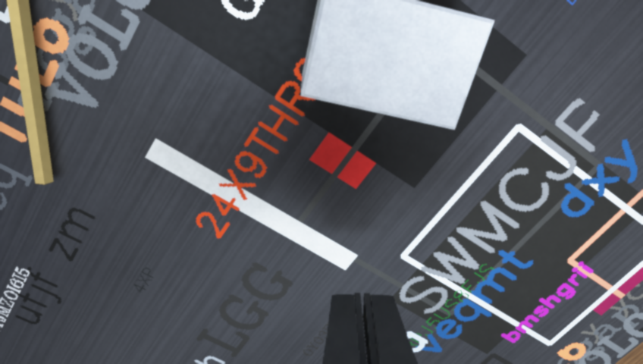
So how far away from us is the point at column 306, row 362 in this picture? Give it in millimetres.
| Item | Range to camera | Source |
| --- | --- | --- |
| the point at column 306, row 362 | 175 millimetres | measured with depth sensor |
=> 175 millimetres
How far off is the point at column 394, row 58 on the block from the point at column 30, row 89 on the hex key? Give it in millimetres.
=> 102 millimetres
